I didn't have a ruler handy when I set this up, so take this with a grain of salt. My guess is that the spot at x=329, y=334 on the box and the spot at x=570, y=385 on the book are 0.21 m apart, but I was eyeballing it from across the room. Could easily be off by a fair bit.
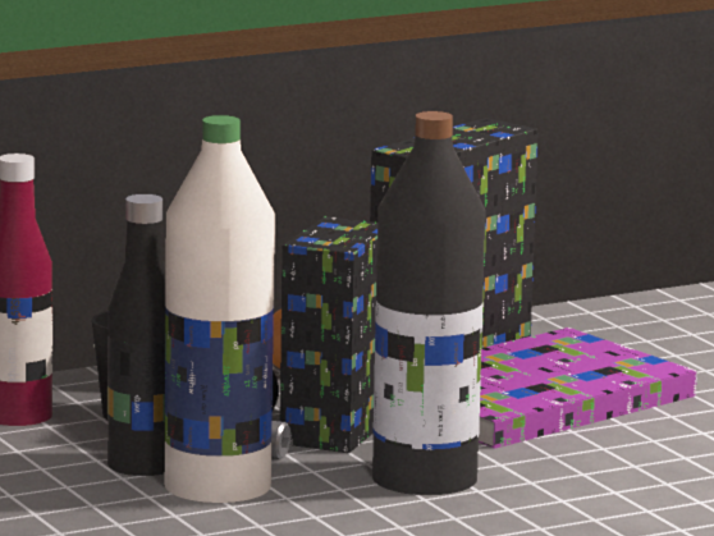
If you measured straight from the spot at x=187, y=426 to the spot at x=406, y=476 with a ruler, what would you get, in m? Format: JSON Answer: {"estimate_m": 0.19}
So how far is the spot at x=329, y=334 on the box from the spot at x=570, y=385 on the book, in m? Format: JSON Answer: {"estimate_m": 0.26}
